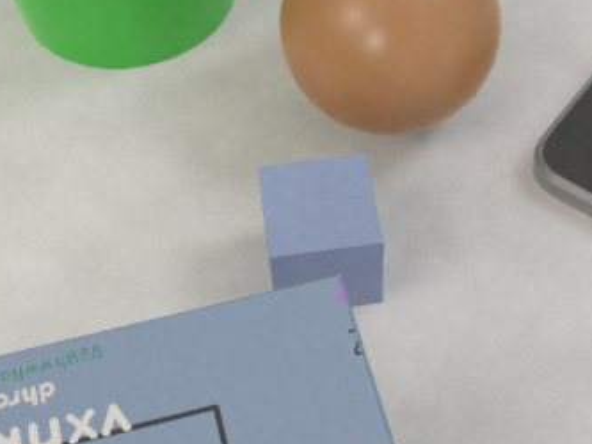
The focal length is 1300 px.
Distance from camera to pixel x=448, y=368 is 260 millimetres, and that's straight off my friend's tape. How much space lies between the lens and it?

260 millimetres

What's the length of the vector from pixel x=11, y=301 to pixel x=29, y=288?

4 millimetres

